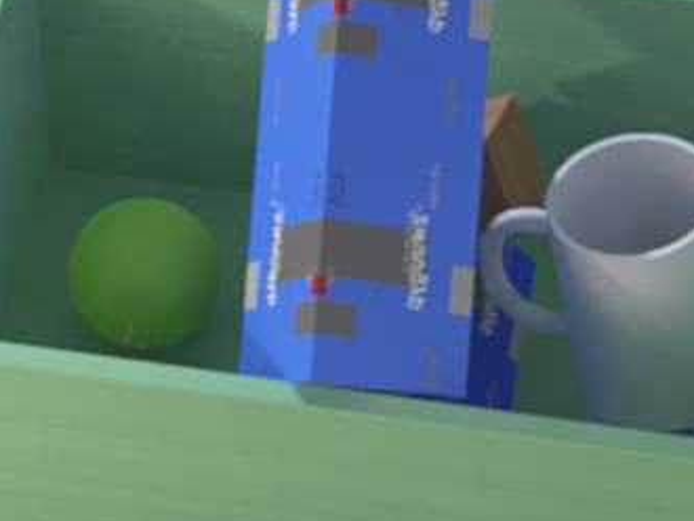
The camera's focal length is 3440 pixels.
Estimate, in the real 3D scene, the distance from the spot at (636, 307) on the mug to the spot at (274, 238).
0.15 m
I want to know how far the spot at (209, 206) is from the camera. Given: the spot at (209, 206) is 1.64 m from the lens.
1.64 m
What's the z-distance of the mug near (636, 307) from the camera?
1.41 m
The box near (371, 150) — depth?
1.36 m
